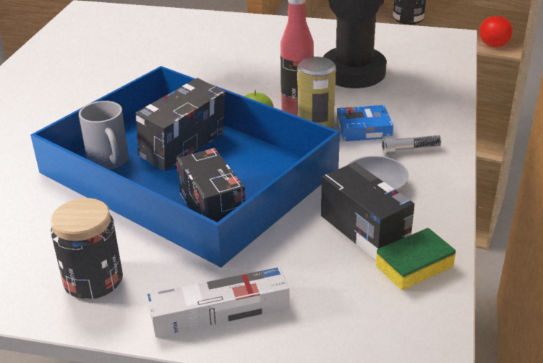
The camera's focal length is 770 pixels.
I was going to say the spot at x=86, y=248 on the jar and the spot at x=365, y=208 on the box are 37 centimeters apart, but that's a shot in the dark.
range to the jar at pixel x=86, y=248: 98 centimeters.
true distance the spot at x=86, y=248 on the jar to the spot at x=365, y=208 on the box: 38 centimeters.
